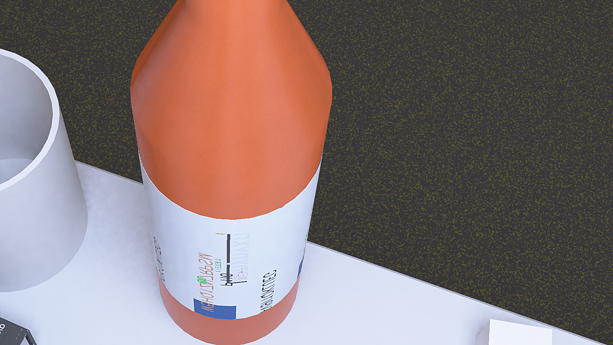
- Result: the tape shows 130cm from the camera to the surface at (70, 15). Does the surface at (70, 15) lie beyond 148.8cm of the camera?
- no
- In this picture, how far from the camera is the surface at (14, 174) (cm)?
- 44.9cm
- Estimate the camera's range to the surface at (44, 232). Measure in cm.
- 39.4cm
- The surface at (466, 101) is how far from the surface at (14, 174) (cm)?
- 91cm
